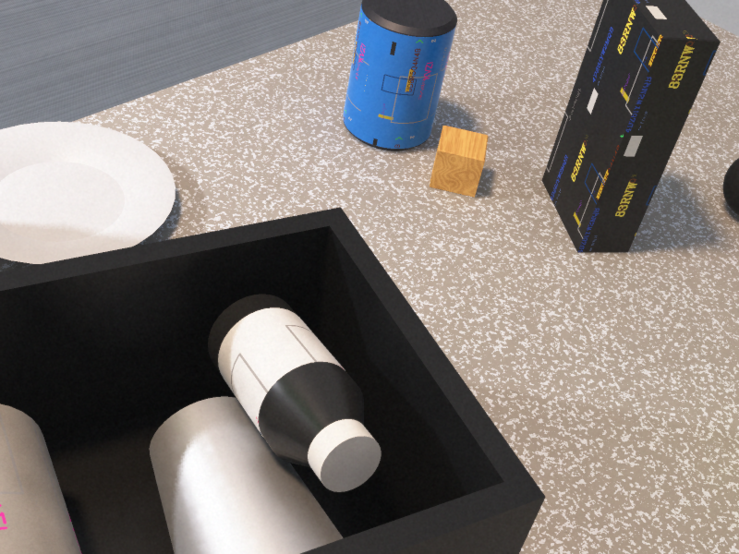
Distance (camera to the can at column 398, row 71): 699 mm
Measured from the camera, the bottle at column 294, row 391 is 418 mm away.
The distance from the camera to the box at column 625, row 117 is 623 mm.
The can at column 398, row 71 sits 699 mm from the camera.
